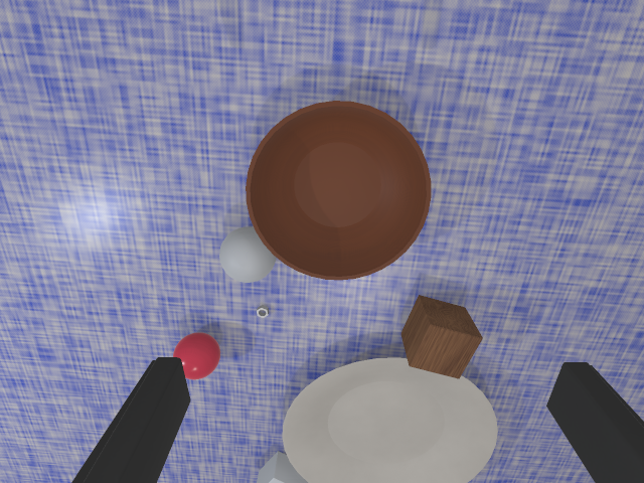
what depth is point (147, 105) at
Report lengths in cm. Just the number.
25.3
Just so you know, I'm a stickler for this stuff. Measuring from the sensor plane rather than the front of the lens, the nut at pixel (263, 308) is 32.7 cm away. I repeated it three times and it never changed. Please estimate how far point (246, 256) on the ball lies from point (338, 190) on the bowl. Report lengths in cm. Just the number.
8.7
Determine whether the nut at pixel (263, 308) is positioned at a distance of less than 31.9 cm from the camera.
No.
